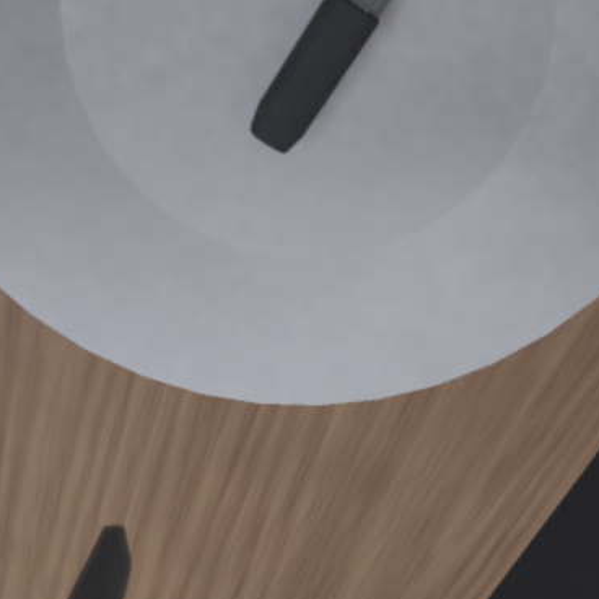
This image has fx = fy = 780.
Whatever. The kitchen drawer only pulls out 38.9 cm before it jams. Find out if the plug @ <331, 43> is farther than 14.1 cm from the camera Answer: Yes.
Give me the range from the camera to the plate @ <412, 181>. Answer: Its depth is about 22.4 cm.
